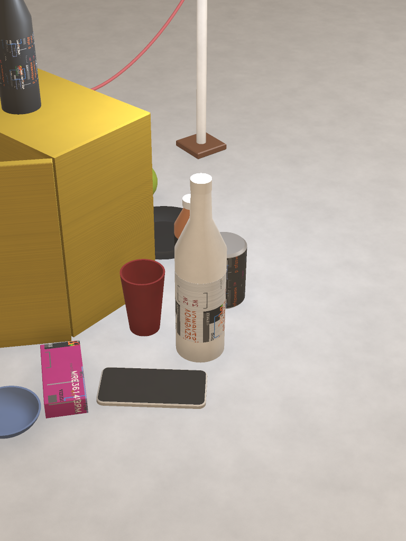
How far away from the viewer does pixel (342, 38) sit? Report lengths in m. 2.441
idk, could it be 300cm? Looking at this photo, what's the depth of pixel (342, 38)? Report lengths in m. 2.441
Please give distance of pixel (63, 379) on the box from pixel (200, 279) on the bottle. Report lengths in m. 0.246
